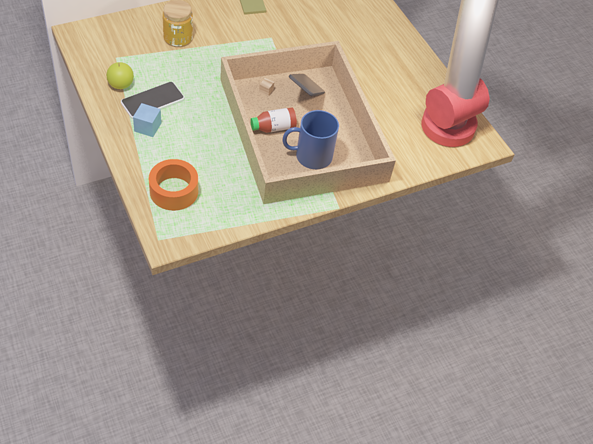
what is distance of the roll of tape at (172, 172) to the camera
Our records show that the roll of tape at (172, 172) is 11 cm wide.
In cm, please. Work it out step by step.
Physical size ≈ 11.0 cm (given)
Endpoints: (149, 184), (198, 184)
Apparent size = 198 - 149 = 49 px
Focal length ≈ 820 px
Distance from the camera = focal length × physical size / apparent size = 820 × 11.0 / 49 = 184.1 cm
